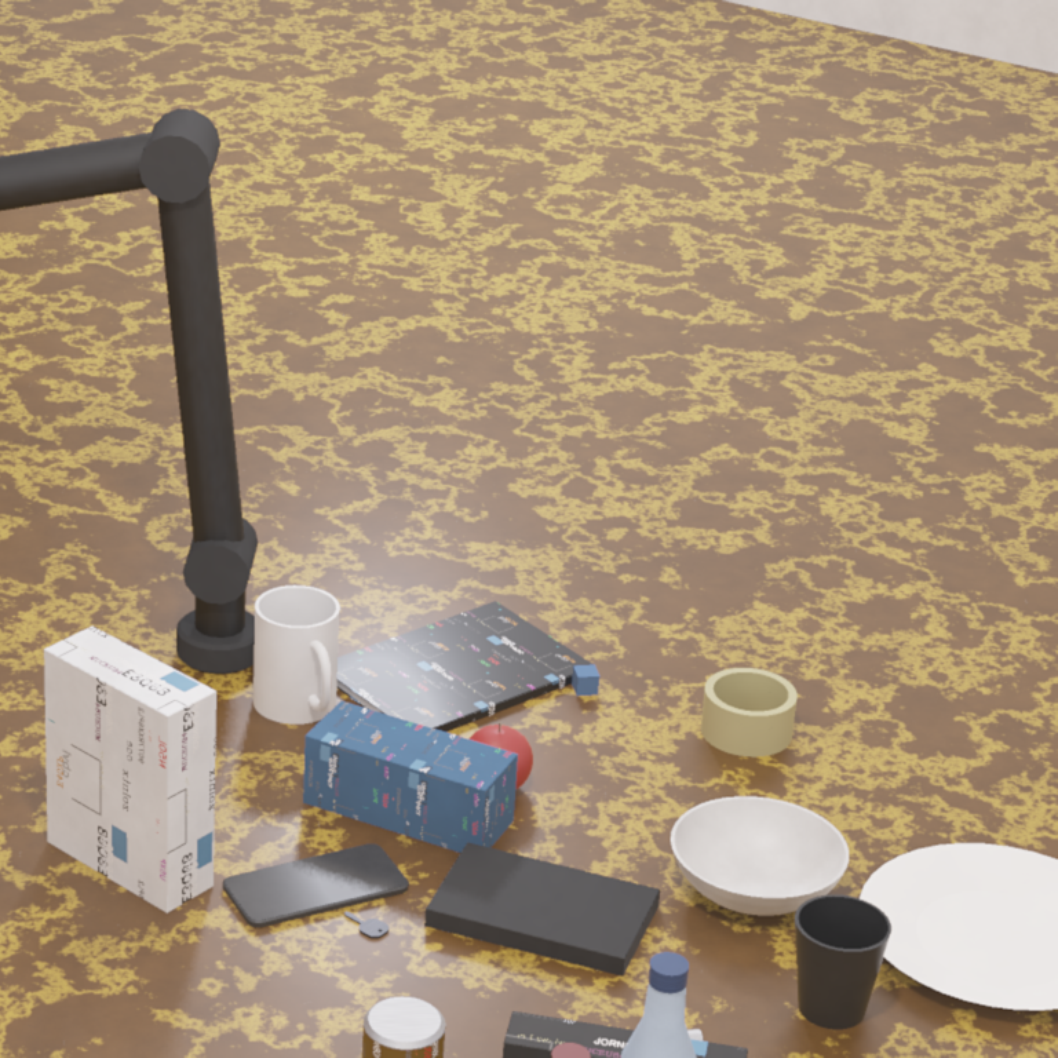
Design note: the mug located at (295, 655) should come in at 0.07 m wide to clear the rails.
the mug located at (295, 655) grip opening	0.08 m
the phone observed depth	2.74 m
